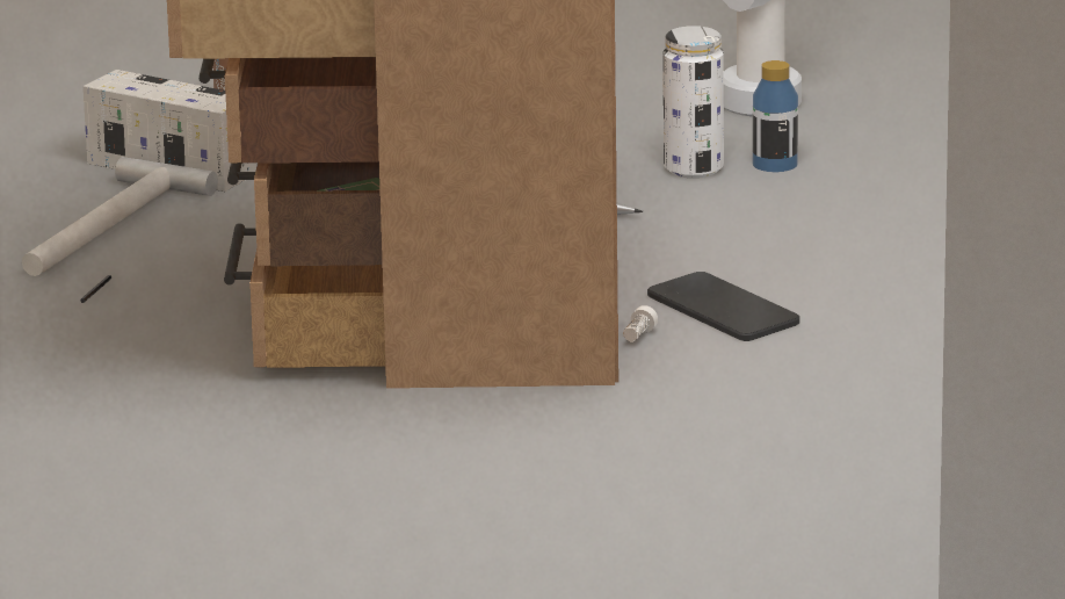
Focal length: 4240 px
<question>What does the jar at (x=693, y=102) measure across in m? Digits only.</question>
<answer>0.06</answer>
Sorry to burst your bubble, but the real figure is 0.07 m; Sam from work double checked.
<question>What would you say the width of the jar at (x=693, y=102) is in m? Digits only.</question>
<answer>0.07</answer>
